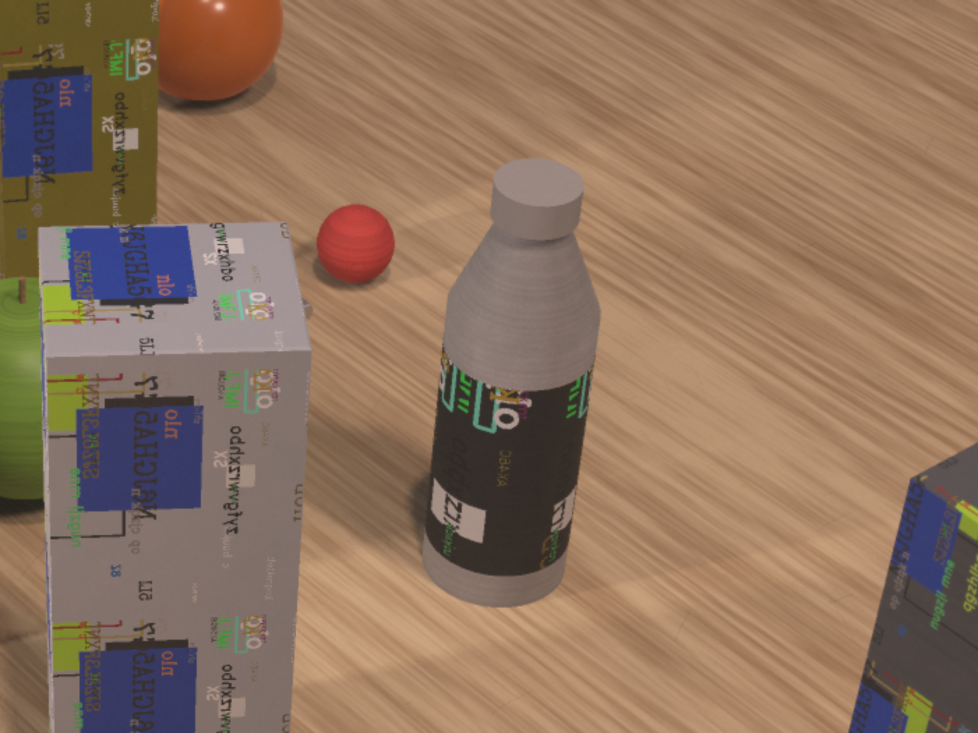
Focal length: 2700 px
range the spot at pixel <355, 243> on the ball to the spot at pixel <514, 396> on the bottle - 21.6 cm
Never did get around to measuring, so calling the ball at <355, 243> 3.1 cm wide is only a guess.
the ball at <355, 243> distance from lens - 111.5 cm
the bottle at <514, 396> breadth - 5.1 cm
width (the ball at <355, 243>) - 3.2 cm
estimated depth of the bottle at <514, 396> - 92.1 cm
